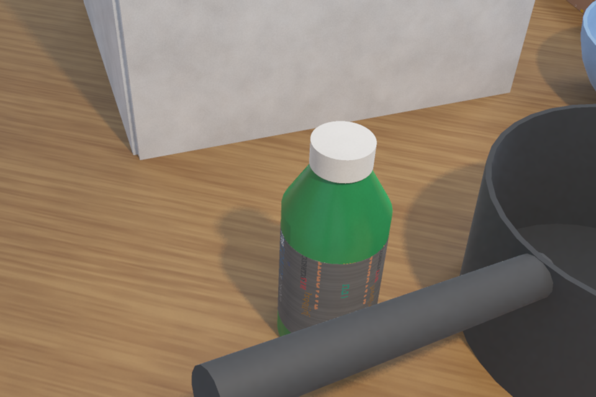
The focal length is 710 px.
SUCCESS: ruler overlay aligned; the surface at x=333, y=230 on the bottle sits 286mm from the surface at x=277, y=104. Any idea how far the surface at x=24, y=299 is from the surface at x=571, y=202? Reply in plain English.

A straight line from the surface at x=24, y=299 to the surface at x=571, y=202 would be 448mm long.

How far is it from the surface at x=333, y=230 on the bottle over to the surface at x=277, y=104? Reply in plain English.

The vector from the surface at x=333, y=230 on the bottle to the surface at x=277, y=104 has a length of 286mm.

